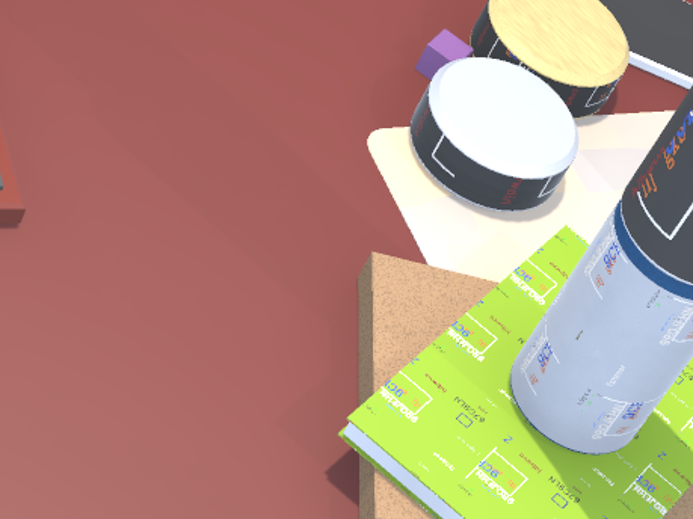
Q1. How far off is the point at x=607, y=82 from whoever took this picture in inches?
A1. about 47.5 inches

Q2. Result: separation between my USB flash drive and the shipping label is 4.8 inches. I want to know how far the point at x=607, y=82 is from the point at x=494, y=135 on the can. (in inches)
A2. about 4 inches

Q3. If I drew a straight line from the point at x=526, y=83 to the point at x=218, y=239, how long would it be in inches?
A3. about 8 inches

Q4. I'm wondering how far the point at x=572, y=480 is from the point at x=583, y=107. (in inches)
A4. about 11 inches

